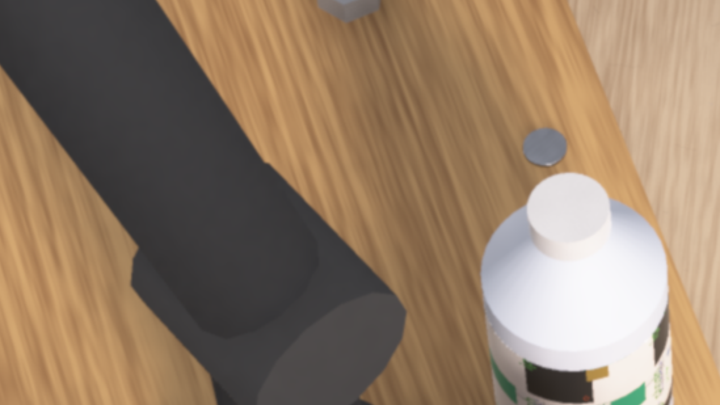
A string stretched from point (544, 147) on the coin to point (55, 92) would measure 0.5 m.
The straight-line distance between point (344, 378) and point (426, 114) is 0.3 m.
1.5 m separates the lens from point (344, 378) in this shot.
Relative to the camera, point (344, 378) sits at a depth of 1.5 m.
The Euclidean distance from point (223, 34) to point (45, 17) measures 0.5 m.
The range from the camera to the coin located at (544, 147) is 1.7 m.
